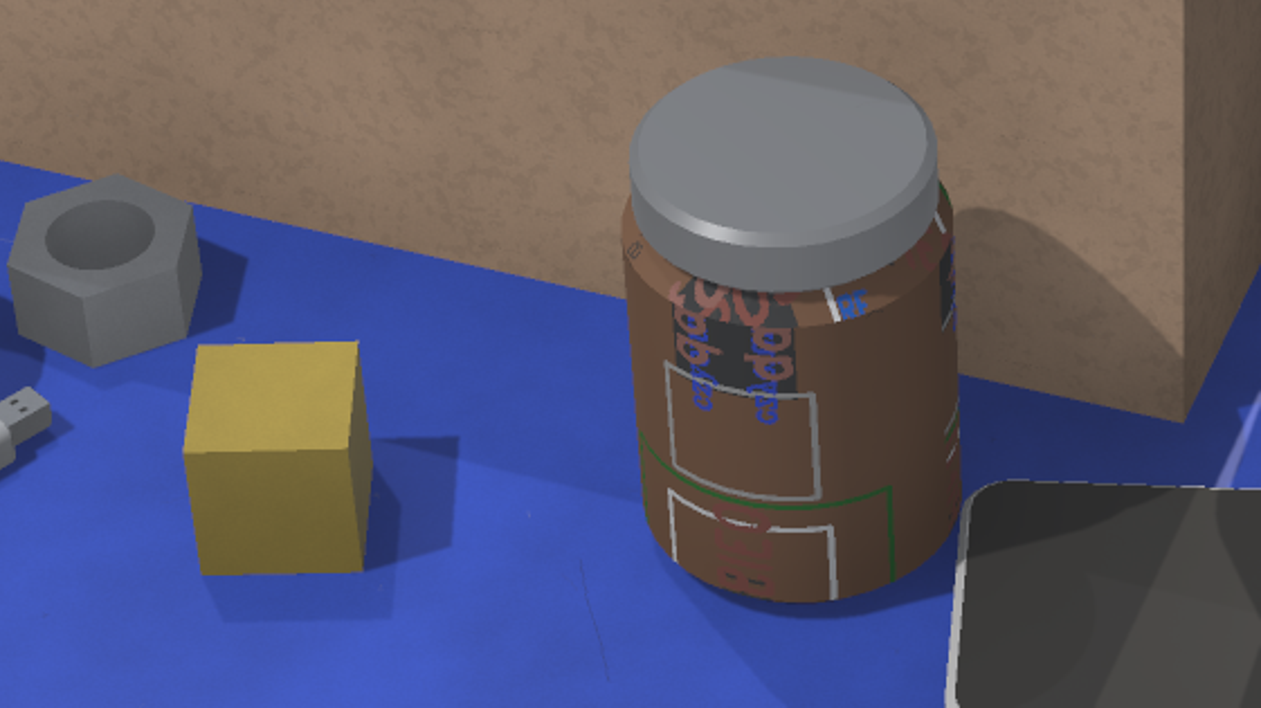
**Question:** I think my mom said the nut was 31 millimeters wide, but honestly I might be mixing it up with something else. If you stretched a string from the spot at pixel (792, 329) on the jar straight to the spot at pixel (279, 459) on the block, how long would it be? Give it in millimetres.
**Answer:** Just about 118 millimeters.

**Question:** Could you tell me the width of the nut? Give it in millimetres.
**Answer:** About 42 millimeters.

